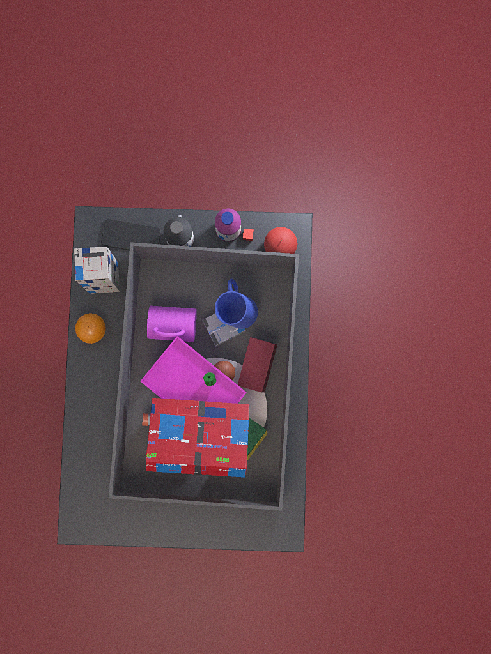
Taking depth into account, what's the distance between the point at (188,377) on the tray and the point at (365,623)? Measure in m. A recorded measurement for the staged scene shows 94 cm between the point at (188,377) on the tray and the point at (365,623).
0.94 meters
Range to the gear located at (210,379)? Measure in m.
~1.9 meters
